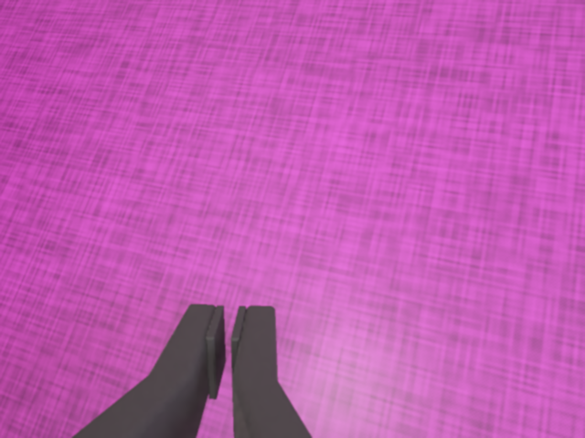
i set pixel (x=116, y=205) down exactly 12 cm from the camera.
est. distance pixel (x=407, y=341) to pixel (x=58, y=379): 9 cm
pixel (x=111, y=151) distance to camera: 13 cm
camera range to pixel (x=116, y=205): 12 cm
